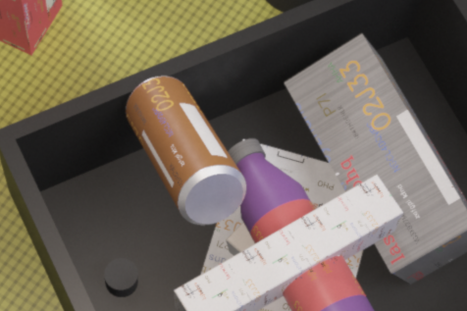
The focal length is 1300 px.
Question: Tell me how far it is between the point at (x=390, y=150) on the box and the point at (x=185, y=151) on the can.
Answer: approx. 19.1 centimetres

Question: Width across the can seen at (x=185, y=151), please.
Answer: approx. 5 centimetres

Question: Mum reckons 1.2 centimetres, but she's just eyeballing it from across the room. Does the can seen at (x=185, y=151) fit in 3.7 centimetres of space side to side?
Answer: no

